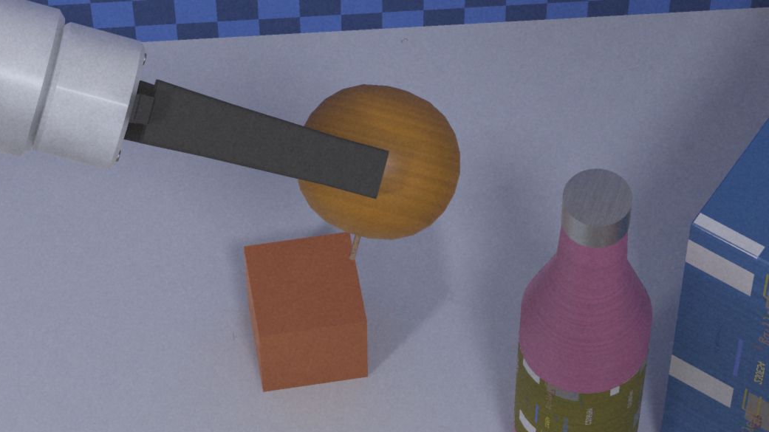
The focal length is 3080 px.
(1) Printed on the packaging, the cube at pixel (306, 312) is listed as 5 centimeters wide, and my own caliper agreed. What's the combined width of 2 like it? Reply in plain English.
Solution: That would be 10 centimeters.
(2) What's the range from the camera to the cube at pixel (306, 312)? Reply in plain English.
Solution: Depth: 135 centimeters.
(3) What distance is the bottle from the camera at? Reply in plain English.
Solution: 124 centimeters.
